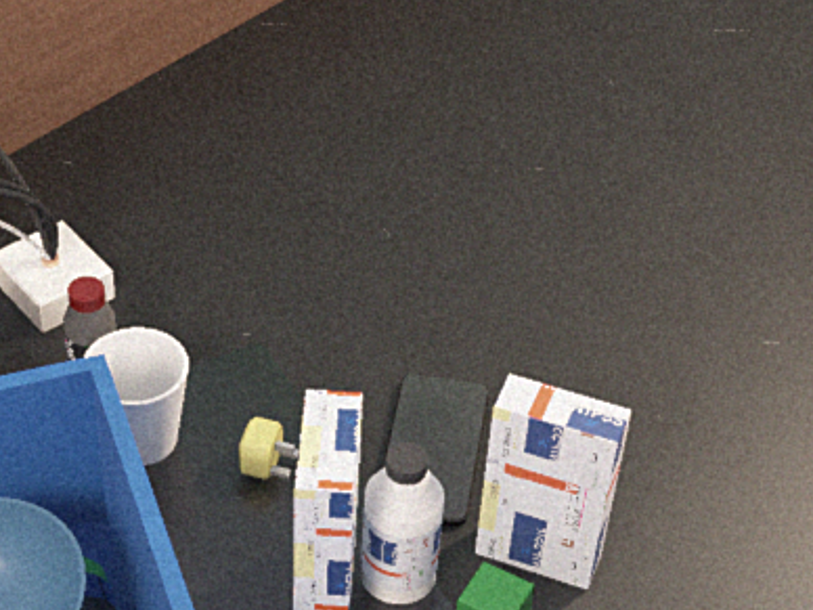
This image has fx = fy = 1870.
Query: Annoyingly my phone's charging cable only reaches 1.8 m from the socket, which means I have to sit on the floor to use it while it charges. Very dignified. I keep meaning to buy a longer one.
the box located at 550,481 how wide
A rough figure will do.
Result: Approximately 0.1 m.
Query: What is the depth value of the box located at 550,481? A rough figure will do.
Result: Approximately 1.4 m.
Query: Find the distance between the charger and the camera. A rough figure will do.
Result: Approximately 1.5 m.
